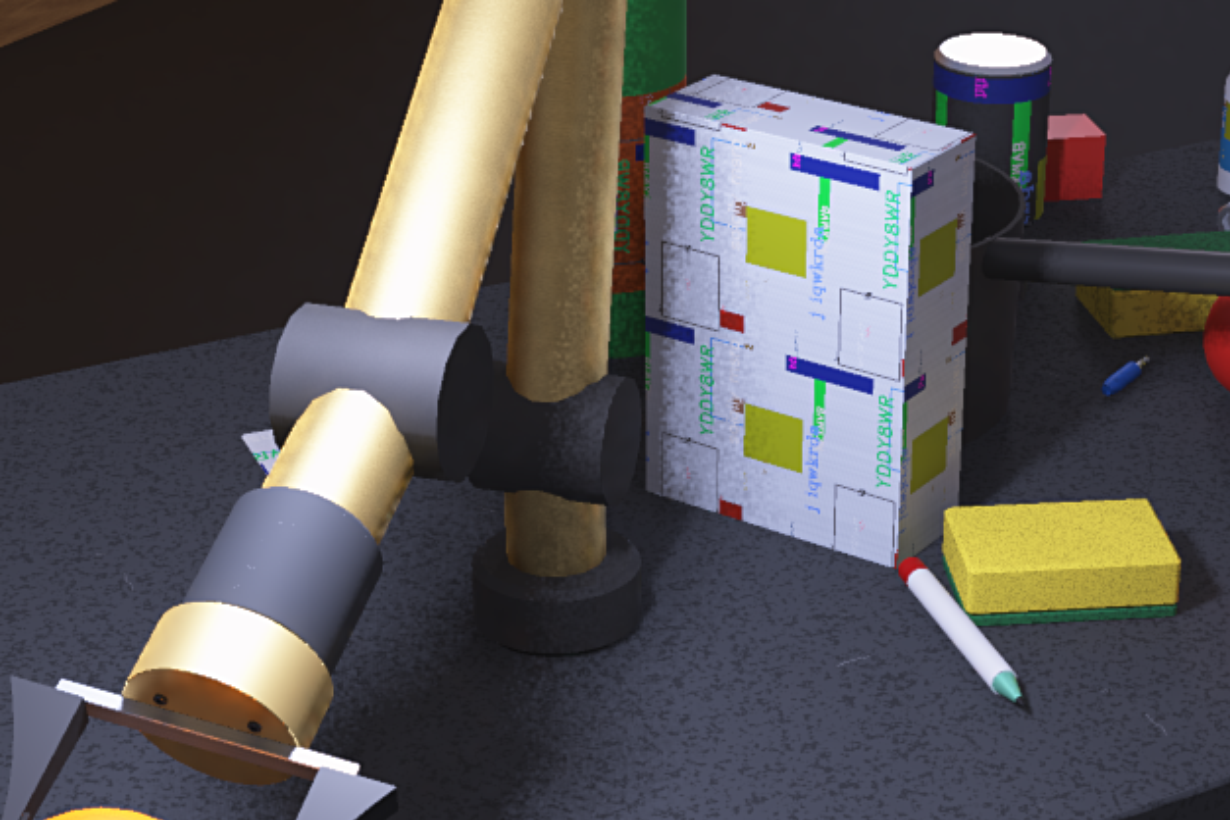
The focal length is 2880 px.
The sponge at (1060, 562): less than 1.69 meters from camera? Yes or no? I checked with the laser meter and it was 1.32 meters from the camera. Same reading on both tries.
Yes.
